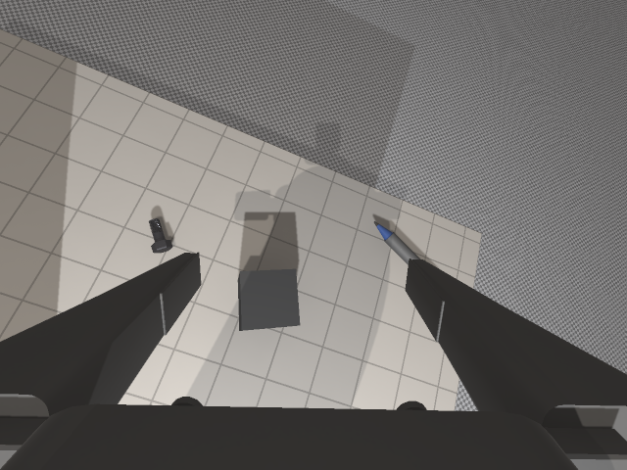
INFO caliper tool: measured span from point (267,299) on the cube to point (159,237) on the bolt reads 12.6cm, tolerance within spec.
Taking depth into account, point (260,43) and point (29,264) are 154.2cm apart.
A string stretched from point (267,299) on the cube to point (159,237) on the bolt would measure 12.6cm.
